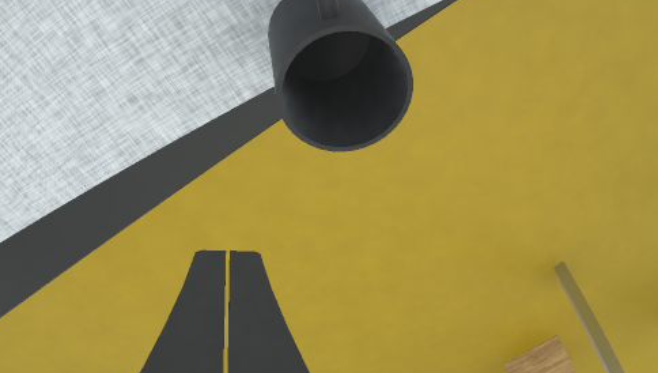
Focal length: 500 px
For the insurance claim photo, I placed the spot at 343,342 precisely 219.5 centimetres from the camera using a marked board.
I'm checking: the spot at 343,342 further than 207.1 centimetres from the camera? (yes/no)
Yes.
